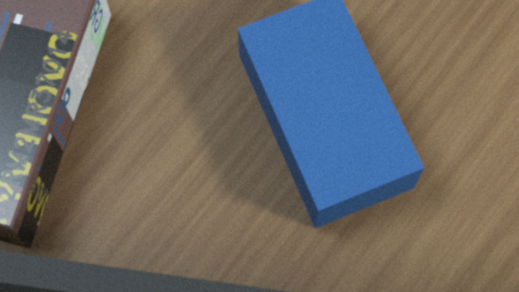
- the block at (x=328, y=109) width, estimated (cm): 4.1
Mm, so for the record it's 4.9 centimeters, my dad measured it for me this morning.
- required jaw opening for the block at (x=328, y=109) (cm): 4.9
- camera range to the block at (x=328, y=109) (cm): 42
